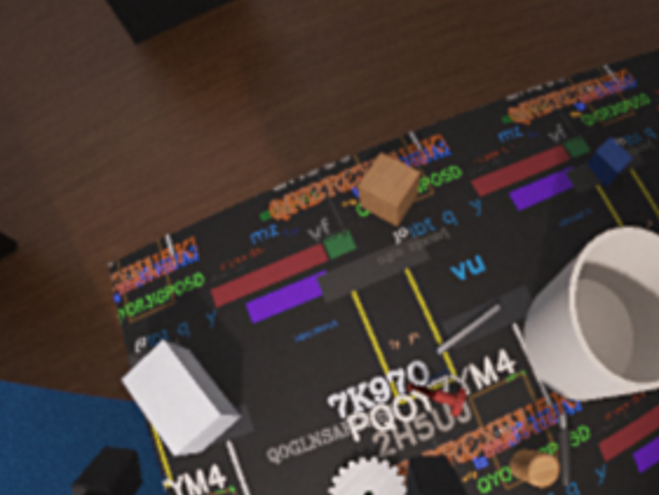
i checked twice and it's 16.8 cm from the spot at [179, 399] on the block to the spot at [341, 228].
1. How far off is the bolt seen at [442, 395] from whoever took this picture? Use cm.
Around 28.1 cm.
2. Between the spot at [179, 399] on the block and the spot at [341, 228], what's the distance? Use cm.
16.8 cm.
